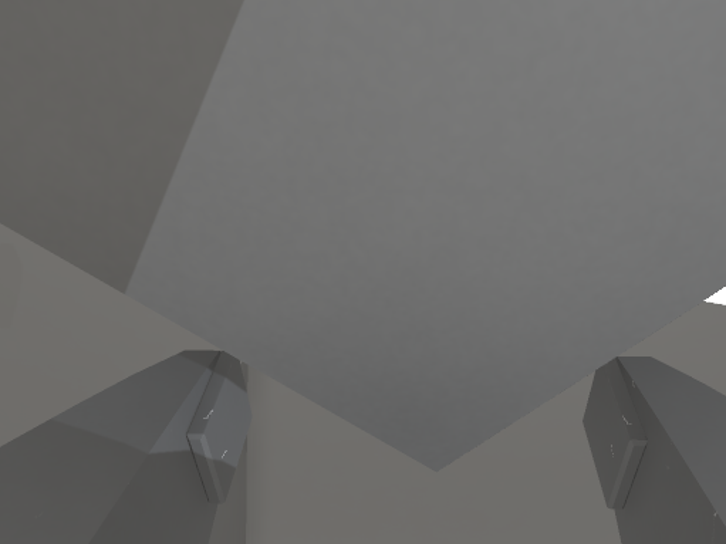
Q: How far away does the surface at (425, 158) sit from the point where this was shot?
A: It's roughly 1.5in from the lens.
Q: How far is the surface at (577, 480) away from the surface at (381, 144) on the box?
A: It comes to 53.3in.
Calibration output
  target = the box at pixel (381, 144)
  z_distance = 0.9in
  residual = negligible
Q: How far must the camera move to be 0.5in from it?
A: It works out to 0.4in.
